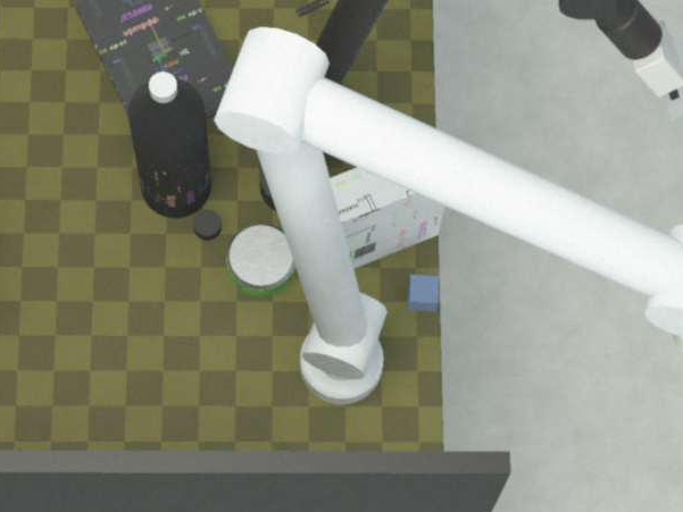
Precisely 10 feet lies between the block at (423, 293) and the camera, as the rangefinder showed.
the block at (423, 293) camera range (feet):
10
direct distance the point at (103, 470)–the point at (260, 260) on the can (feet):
3
